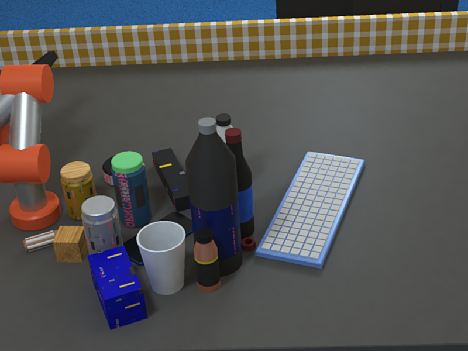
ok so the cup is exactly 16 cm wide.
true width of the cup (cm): 16
